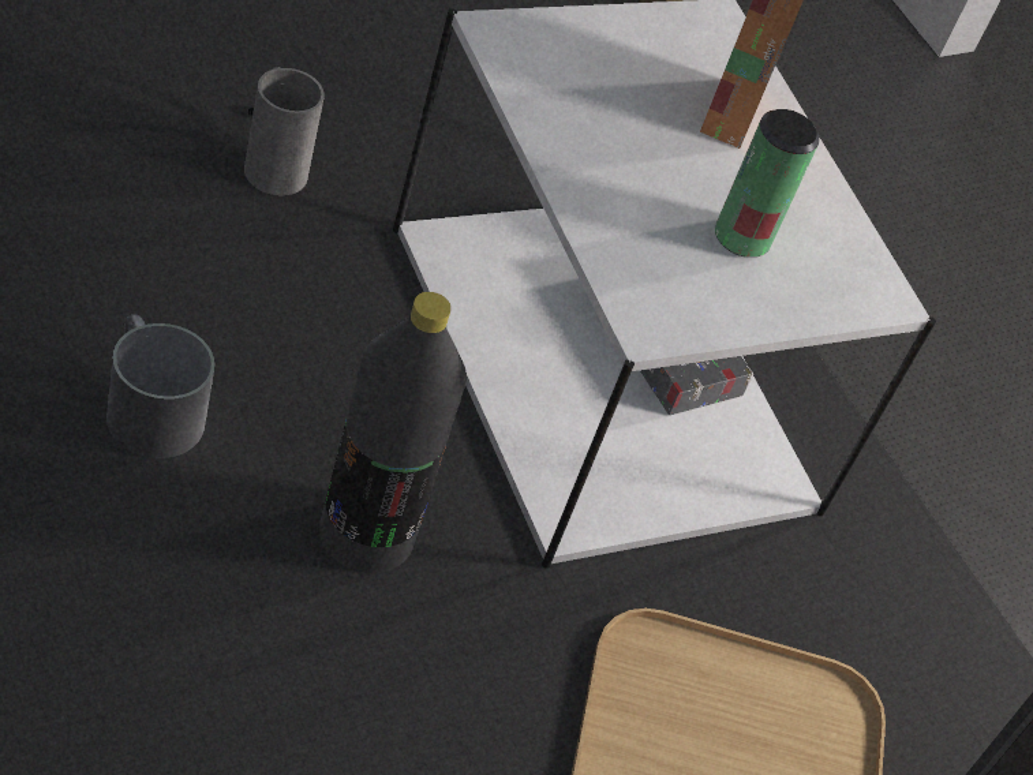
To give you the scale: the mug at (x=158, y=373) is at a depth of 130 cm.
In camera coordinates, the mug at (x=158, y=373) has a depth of 130 cm.
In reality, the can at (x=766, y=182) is 4 cm wide.
